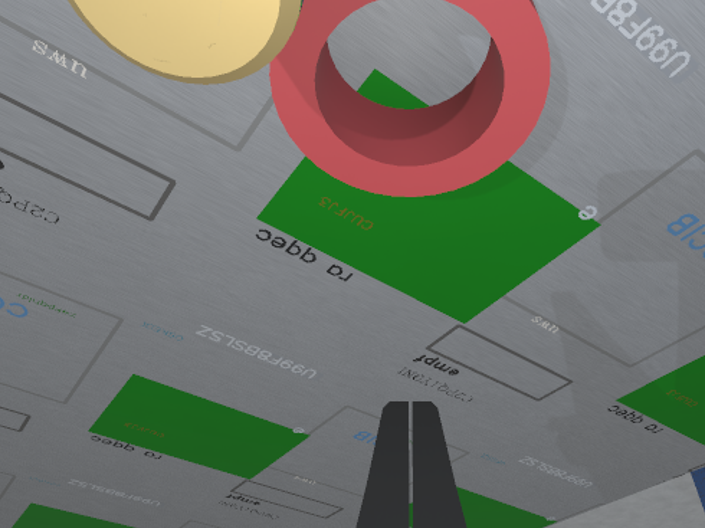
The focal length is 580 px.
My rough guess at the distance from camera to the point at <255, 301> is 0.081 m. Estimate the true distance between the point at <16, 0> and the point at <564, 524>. It comes to 2.629 m.
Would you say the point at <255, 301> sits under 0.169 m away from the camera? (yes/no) no
